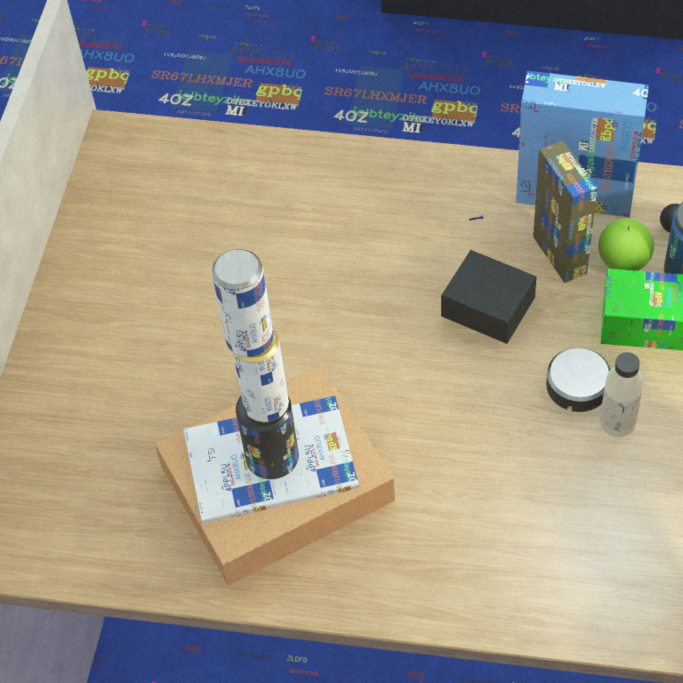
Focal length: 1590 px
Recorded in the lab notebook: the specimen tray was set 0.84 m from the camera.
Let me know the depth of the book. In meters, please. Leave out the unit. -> 1.95
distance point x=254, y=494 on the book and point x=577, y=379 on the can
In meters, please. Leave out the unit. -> 0.45
